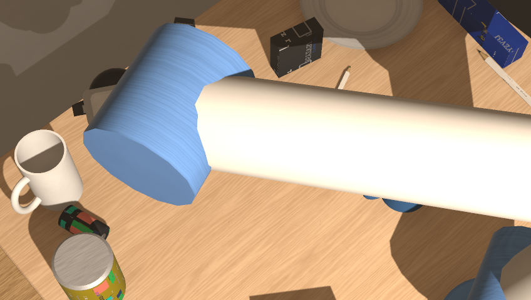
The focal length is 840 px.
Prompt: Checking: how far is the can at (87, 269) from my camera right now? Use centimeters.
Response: about 100.1 centimeters

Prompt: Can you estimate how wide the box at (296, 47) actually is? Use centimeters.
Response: about 8.5 centimeters

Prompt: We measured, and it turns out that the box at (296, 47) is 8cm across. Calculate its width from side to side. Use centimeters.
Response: 8 centimeters

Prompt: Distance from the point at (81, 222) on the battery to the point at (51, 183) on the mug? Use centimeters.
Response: about 6.4 centimeters

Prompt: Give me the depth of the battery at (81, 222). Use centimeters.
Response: about 104.5 centimeters

